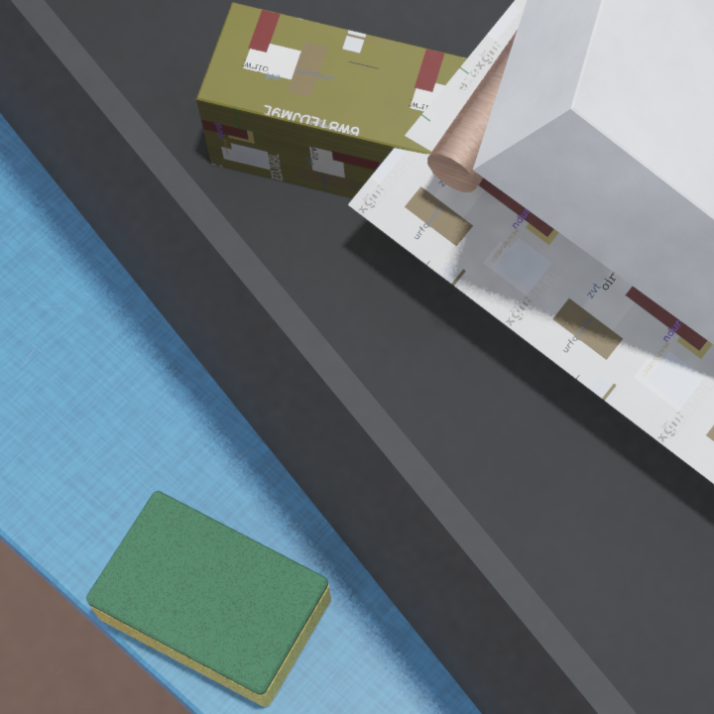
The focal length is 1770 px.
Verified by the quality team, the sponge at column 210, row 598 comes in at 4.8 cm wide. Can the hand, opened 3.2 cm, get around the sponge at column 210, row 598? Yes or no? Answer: no
